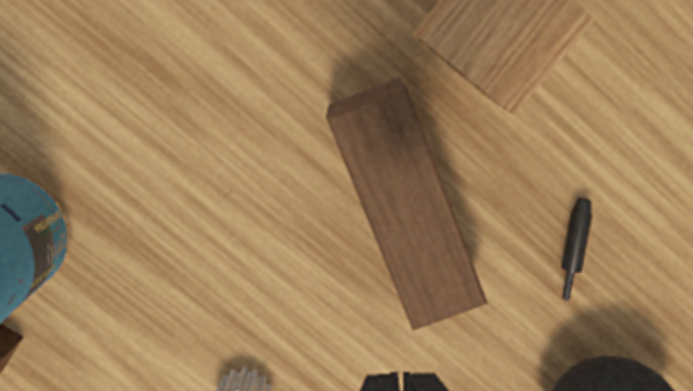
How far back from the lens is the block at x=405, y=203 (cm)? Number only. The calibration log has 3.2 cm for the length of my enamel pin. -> 25.4
